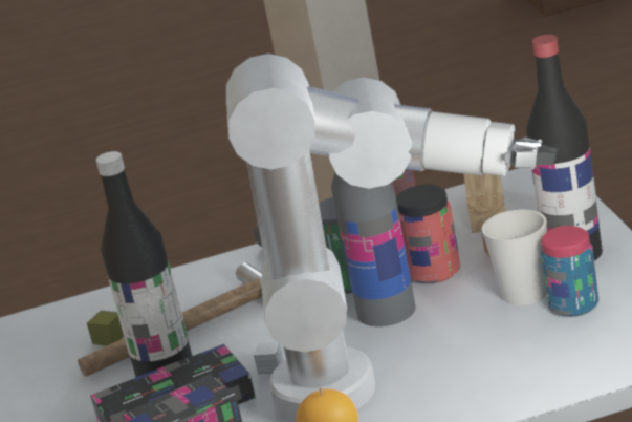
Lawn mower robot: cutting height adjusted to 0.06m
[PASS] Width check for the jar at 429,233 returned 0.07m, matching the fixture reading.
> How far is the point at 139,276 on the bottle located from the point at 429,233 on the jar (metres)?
0.41m
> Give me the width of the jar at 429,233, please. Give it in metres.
You said it's 0.07m.
